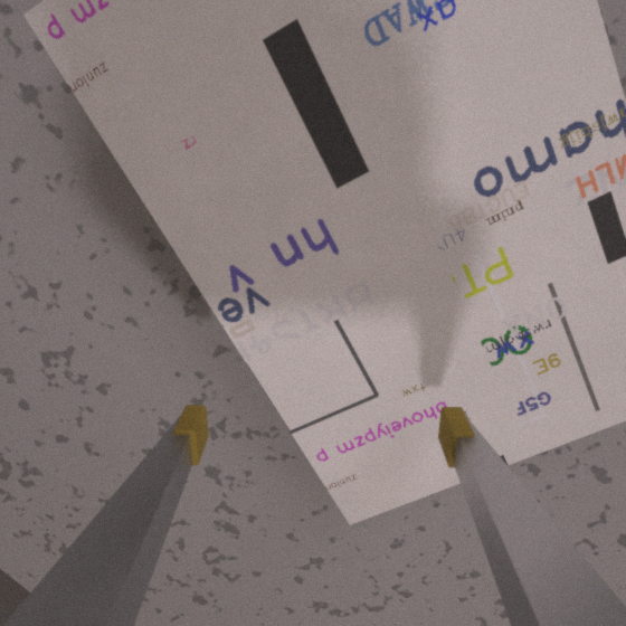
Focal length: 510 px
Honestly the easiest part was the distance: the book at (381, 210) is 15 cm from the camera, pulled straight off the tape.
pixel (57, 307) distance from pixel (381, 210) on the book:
13 cm
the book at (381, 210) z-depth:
15 cm
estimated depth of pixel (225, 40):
13 cm
